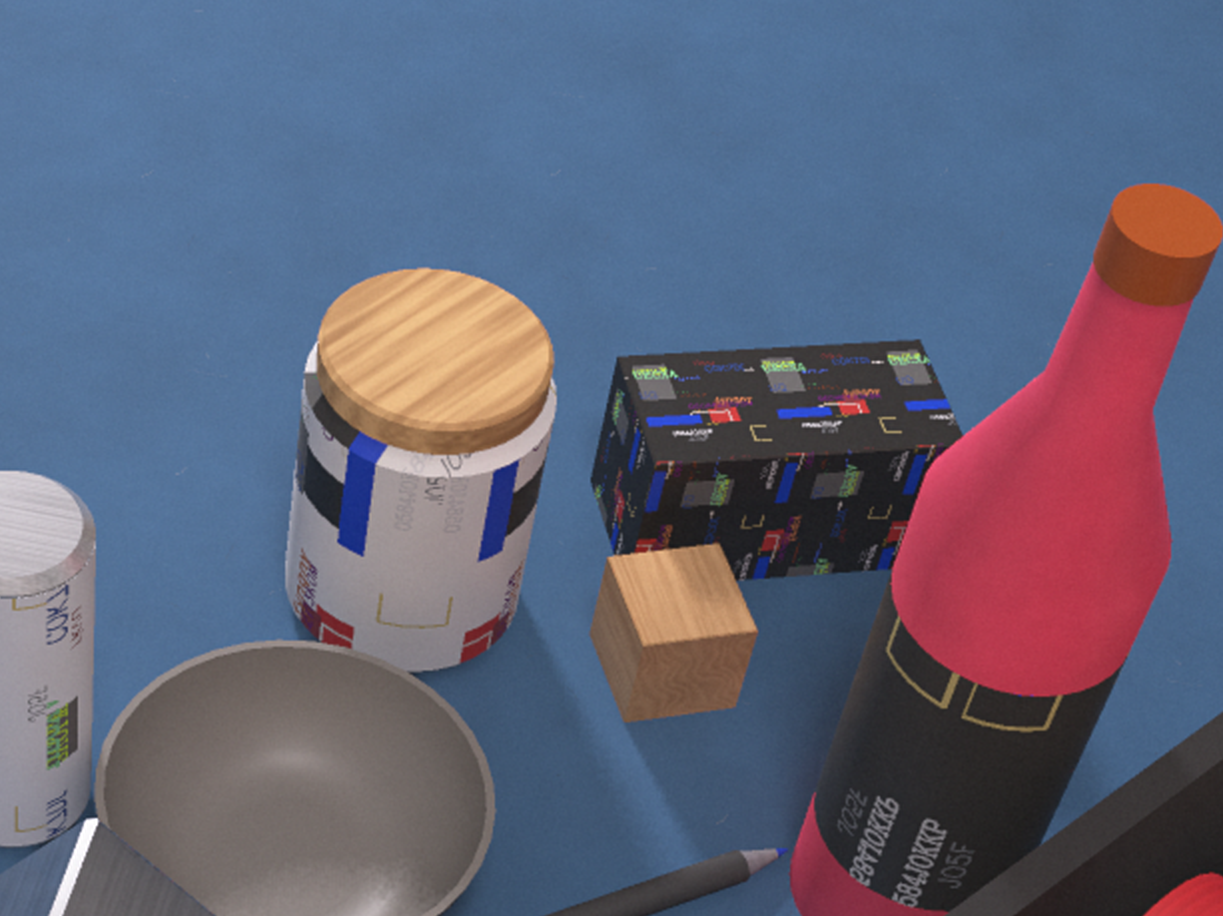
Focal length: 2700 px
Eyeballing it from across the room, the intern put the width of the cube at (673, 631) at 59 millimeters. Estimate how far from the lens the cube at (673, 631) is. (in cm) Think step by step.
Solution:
Actual size ≈ 6.1 cm
Opposite edges: (592, 643), (752, 621)
Apparent size = √((752 - 592)² + (643 - 621)²) = 162 px
Depth = focal length × actual size / apparent size = 2700 × 6.1 / 162 = 101.7 cm
